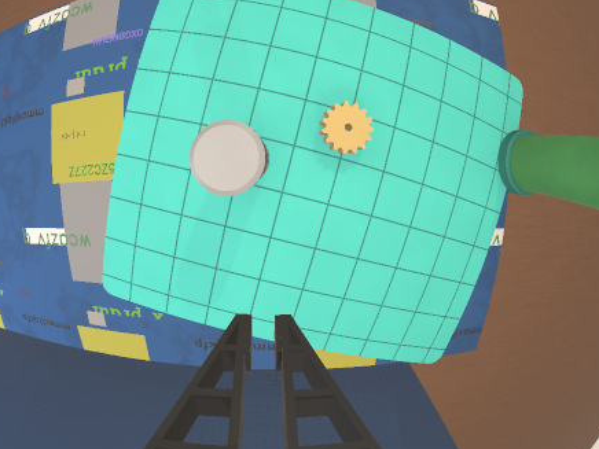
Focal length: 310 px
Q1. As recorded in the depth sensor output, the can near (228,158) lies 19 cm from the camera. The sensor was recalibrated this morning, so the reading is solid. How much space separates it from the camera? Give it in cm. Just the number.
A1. 19

